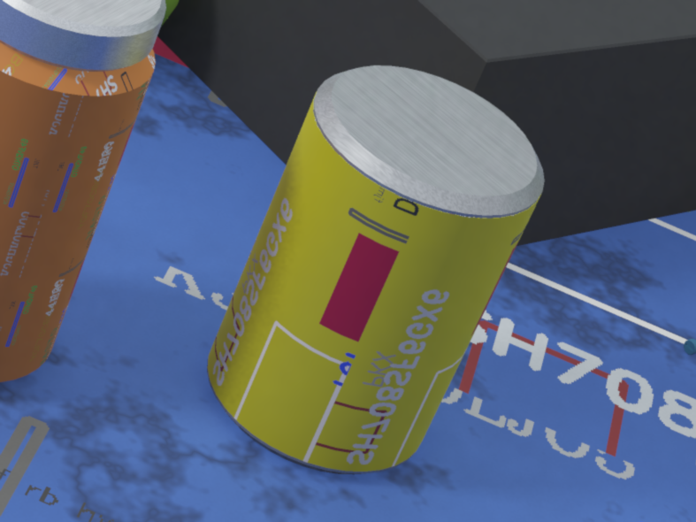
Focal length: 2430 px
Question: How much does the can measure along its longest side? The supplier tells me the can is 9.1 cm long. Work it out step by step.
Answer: Physical span = 9.1 cm, as given
Answer: 9.1 cm
